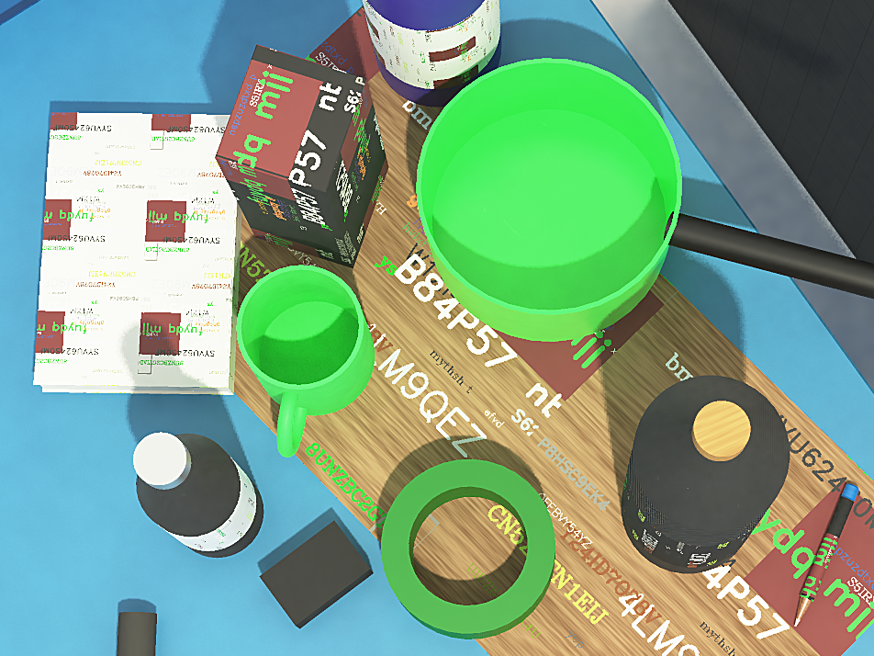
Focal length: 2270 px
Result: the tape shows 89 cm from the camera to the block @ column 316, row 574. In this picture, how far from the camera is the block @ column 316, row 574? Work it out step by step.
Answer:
Distance from the camera = 89.0 cm (as stated)
So the depth is 89.0 cm.
